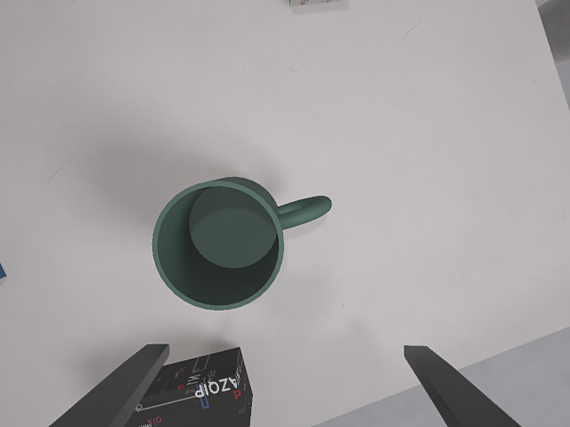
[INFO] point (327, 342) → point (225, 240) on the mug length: 12.1 centimeters
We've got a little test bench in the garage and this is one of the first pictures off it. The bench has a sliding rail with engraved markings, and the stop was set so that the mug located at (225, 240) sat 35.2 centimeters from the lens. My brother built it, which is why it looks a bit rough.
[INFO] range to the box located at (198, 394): 31.9 centimeters
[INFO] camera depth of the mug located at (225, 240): 35.2 centimeters
